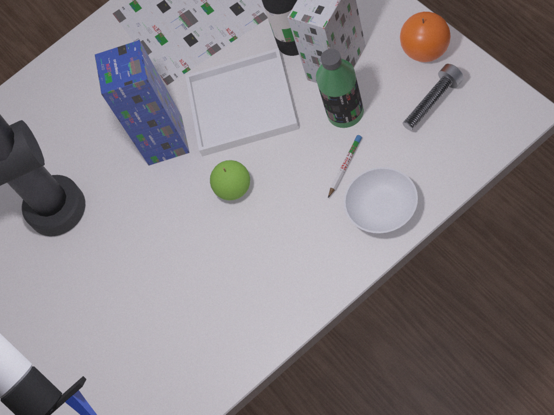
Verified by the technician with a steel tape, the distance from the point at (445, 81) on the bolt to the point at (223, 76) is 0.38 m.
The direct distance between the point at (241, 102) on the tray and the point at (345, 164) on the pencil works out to 0.22 m.
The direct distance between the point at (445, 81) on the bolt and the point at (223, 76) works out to 0.38 m.
